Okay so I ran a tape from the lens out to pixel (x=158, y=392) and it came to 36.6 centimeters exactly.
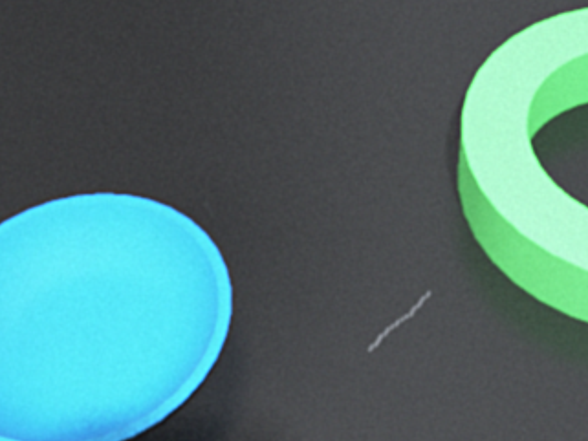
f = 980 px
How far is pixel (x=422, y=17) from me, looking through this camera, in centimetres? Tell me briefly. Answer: 49.4 centimeters from the camera.
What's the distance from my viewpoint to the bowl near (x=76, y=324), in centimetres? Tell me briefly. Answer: 39.2 centimeters from the camera.
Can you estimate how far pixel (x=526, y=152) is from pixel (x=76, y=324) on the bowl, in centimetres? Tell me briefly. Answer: I get 19.3 centimeters.
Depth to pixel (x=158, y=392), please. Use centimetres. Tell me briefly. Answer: 36.6 centimeters from the camera.
